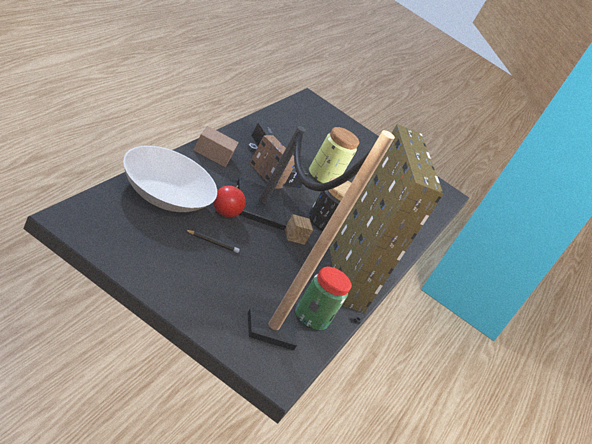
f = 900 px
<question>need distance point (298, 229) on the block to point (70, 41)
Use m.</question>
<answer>2.14 metres</answer>
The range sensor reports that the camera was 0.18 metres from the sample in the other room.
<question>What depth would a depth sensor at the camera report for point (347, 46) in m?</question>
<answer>5 metres</answer>
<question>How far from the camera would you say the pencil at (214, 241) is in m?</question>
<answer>1.63 metres</answer>
